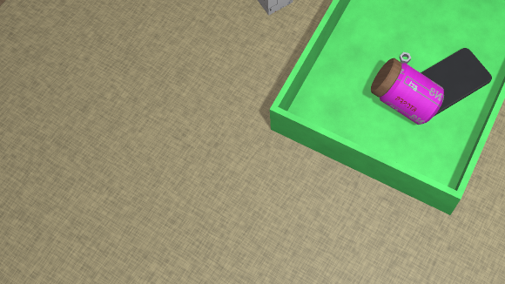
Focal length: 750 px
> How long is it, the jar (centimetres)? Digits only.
10
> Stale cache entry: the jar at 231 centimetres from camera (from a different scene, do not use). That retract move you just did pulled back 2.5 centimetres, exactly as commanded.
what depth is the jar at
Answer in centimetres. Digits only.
109
